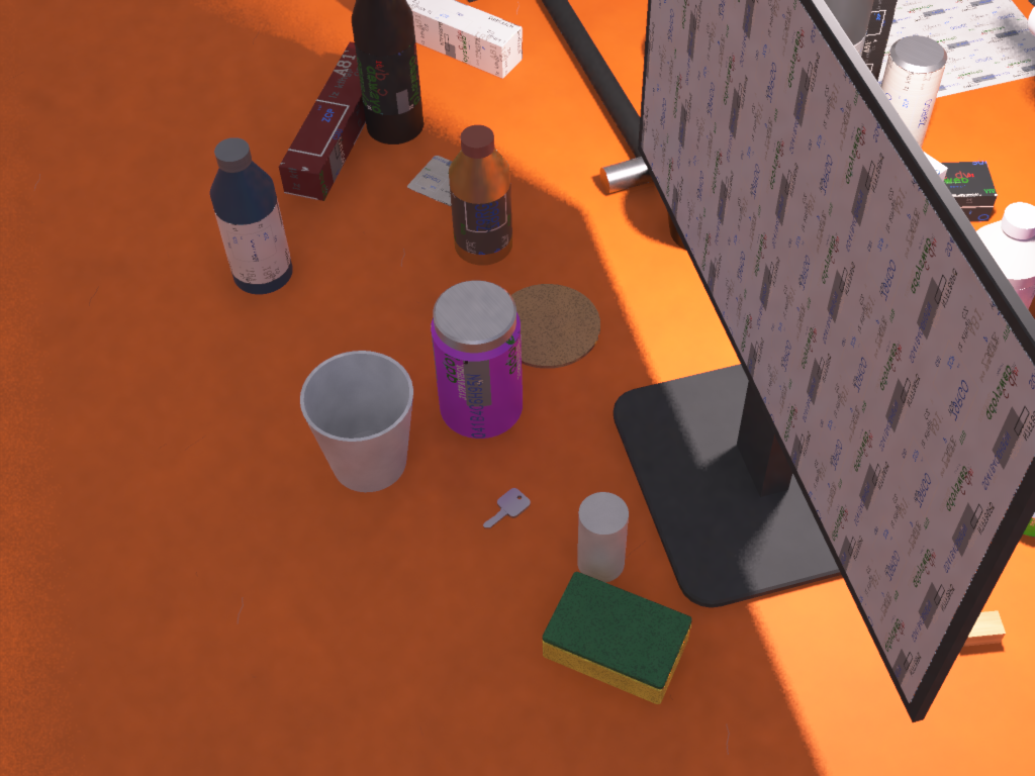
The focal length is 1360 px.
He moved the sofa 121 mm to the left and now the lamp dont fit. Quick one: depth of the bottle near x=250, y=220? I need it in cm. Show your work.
Physical span ≈ 5.5 cm
Edge pixels: (219, 223), (279, 208)
Apparent span = √((279 − 219)² + (223 − 208)²) = 62 px
Distance = focal length × physical span ÷ apparent span = 1360 × 5.5 ÷ 62 = 120.6 cm
